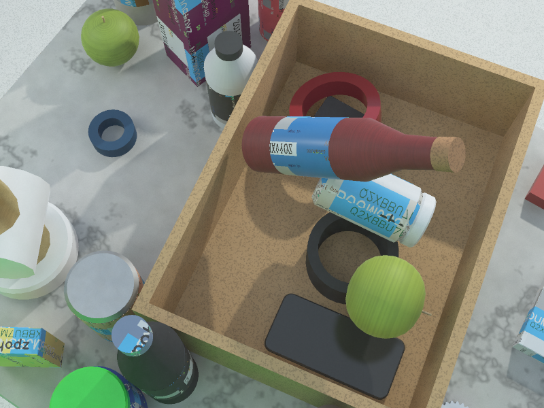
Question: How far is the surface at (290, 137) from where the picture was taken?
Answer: roughly 70 centimeters

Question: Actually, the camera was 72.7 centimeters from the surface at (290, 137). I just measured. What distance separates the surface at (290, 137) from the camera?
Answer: 72.7 centimeters

